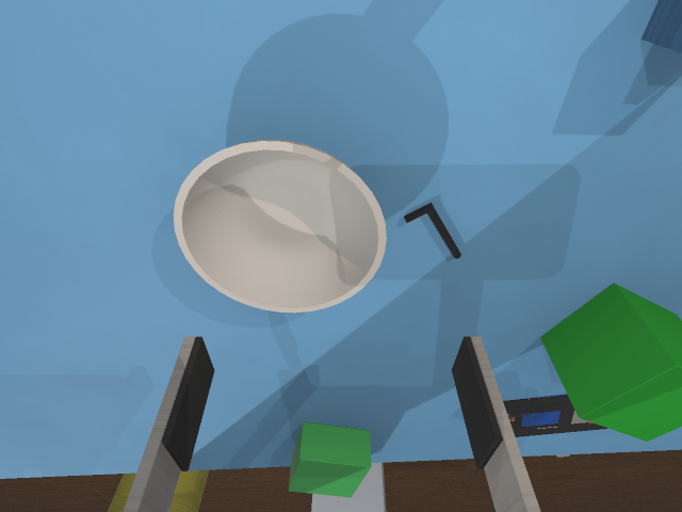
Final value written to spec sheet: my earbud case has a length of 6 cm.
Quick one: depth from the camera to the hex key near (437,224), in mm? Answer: 167 millimeters
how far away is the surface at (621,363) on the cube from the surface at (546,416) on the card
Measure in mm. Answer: 121 millimeters
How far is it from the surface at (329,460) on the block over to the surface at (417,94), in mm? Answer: 243 millimeters
